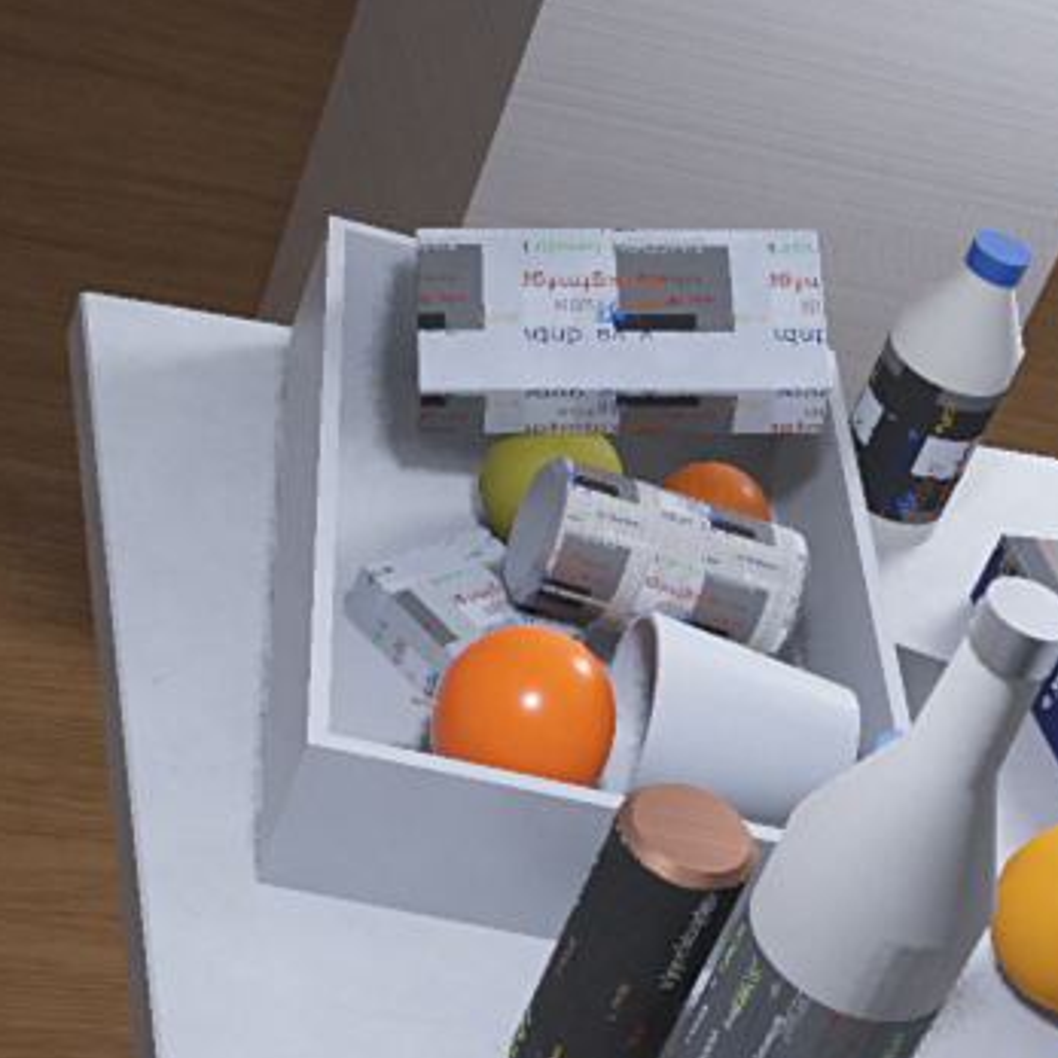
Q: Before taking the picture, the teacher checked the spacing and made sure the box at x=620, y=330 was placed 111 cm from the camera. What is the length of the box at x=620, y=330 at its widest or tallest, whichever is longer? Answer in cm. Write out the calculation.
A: Depth ≈ 111.0 cm (your figure)
Edges: (419, 330), (824, 330)
Size in the image = 824 - 419 = 405 px
Focal length ≈ 2890 px
True size = depth * size in the image / focal length = 111.0 * 405 / 2890 = 15.6 cm
